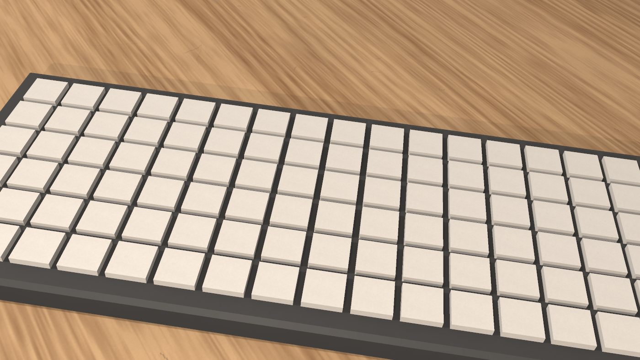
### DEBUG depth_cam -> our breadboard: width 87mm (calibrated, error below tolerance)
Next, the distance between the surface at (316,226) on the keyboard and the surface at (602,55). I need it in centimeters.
25.2

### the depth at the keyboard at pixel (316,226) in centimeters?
27.8

